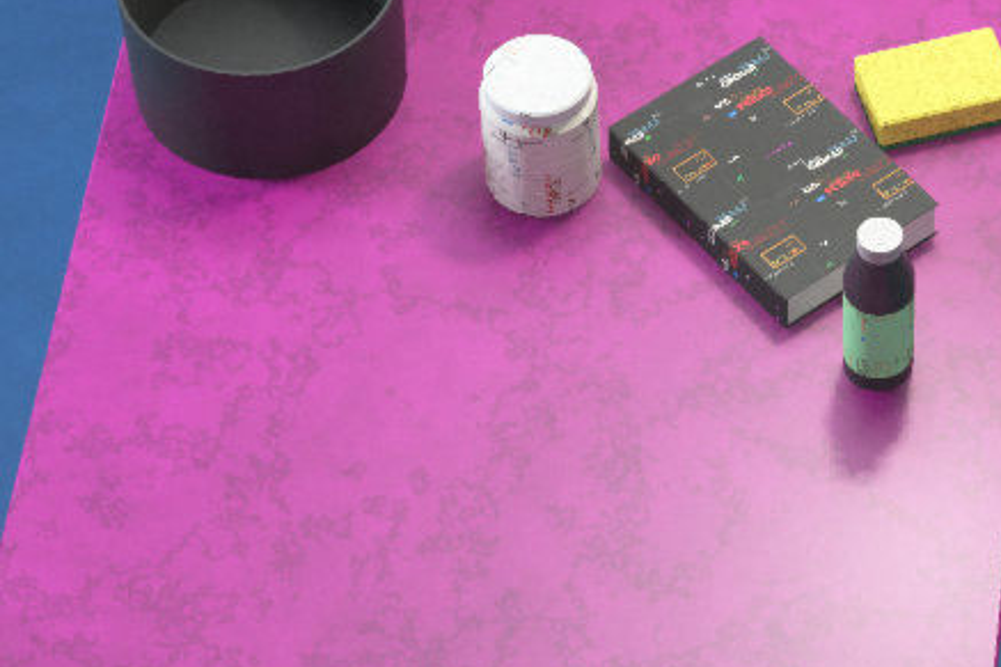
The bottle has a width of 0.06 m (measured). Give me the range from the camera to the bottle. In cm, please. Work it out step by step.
Actual span: about 6.0 cm (your figure)
Edge pixels: (844, 304), (912, 304)
Span in the image = 912 - 844 = 68 px
Focal length: about 5400 px
Distance = focal length * actual span / span in the image = 5400 * 6.0 / 68 = 476.5 cm
